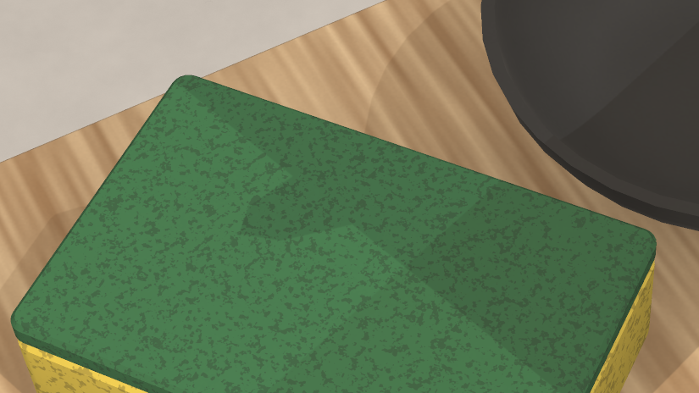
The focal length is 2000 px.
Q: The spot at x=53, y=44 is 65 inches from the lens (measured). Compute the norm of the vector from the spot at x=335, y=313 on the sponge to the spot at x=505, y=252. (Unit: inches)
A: 1.4 inches.
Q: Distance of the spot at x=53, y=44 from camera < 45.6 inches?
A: No.
